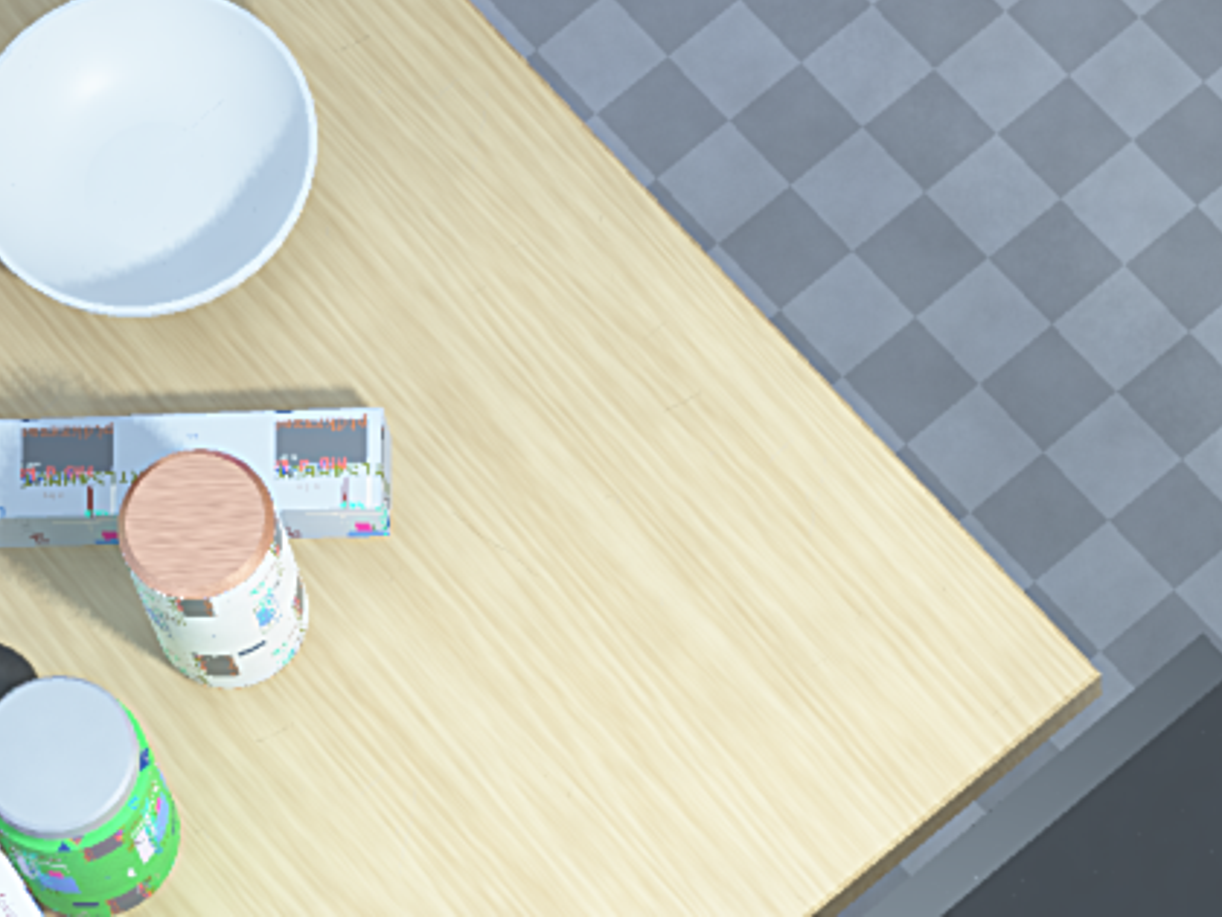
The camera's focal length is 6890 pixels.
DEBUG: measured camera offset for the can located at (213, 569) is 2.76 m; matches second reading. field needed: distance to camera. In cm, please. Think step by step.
Distance from the camera ≈ 276.0 cm, as given
There's nothing to calculate: the depth is 276.0 cm.
